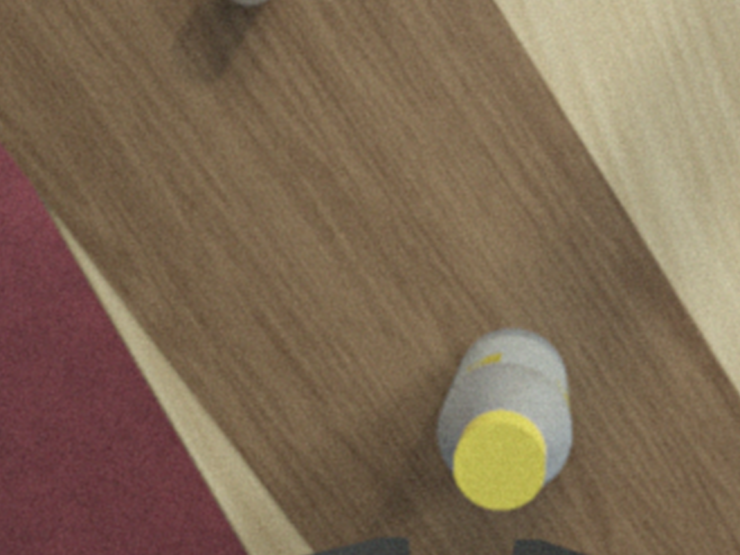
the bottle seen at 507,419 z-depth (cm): 25.4
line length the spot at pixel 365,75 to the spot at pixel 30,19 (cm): 14.2
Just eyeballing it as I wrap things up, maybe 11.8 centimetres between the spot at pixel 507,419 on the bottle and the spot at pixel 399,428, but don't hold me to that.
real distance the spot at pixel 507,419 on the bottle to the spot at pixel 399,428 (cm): 12
